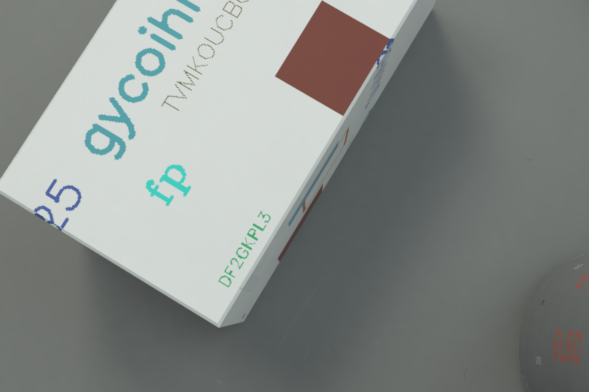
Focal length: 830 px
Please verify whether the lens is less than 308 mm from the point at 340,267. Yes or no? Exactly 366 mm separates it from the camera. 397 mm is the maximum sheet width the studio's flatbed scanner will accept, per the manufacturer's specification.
no
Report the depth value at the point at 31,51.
381 mm
